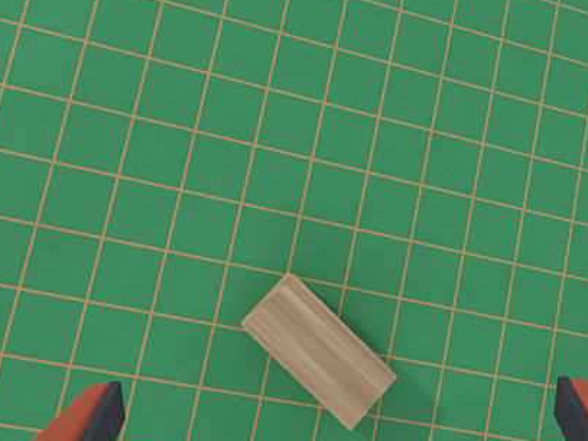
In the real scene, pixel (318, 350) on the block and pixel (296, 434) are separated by 2.9 cm, point to point.
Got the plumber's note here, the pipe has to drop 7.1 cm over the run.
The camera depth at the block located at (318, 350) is 18.9 cm.
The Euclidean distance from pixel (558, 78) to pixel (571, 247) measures 5.7 cm.
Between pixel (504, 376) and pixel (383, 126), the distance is 8.8 cm.
